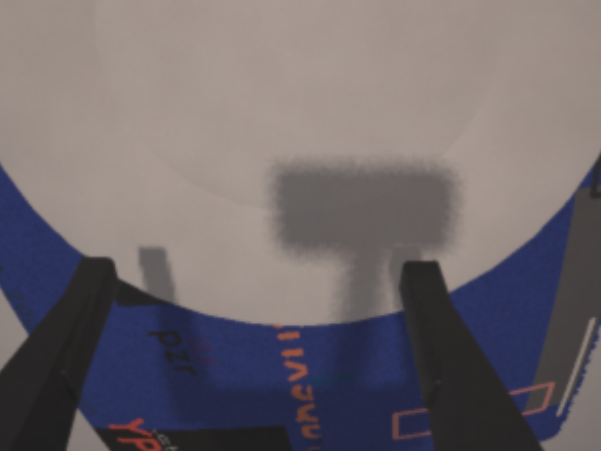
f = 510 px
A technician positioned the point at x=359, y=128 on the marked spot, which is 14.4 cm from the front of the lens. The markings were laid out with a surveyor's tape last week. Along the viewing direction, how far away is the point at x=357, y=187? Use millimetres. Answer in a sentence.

The point at x=357, y=187 is at a depth of 155 mm.

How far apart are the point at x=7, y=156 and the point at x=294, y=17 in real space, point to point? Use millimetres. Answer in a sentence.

As the crow flies, the point at x=7, y=156 to the point at x=294, y=17 is 95 mm.

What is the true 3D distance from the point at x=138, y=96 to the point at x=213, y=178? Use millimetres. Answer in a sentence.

In the real scene, the point at x=138, y=96 and the point at x=213, y=178 are separated by 34 mm, point to point.

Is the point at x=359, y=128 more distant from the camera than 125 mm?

yes

